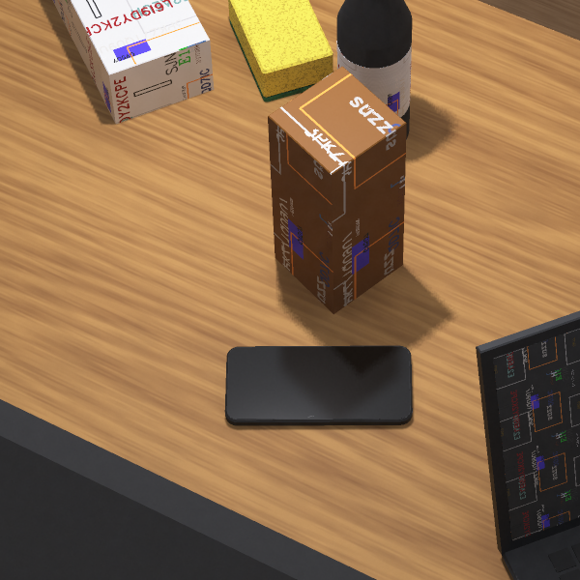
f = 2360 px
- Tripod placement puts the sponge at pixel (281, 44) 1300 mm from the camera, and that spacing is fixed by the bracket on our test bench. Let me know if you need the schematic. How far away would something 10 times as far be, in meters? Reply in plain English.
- Going by the figure you gave, it's 13 meters.
